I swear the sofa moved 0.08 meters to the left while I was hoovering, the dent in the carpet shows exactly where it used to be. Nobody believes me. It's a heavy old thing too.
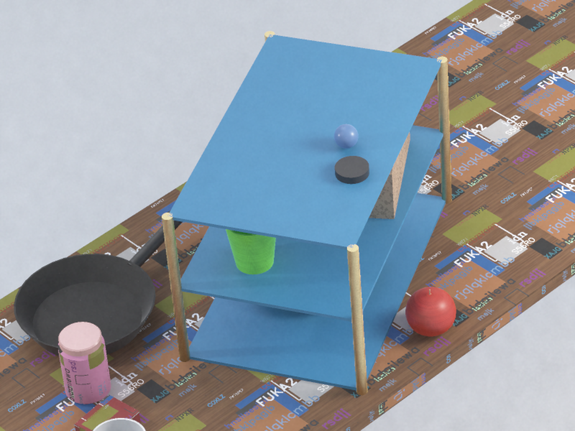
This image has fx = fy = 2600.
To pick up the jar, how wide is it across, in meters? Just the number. 0.07
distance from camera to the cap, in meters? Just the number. 4.16
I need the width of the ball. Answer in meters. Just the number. 0.04
